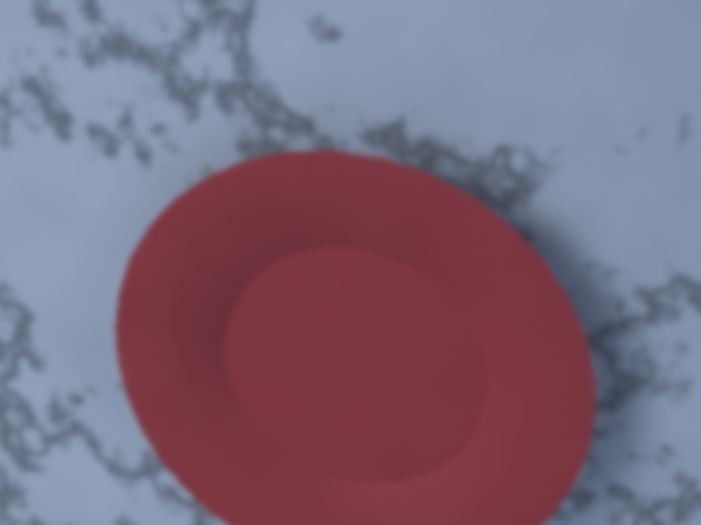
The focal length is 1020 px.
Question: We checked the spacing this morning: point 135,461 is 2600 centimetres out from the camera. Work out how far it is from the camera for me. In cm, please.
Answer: 2600 centimetres can't be right. It looks like about 39.4 centimetres.

